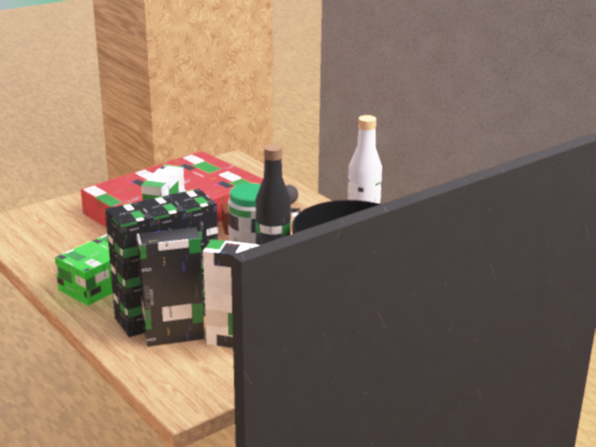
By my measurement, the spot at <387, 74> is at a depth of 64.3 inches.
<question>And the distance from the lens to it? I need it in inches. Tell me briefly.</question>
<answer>The depth is 64.3 inches.</answer>
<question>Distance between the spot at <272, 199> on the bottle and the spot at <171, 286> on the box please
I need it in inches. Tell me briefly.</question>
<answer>I get 8 inches.</answer>
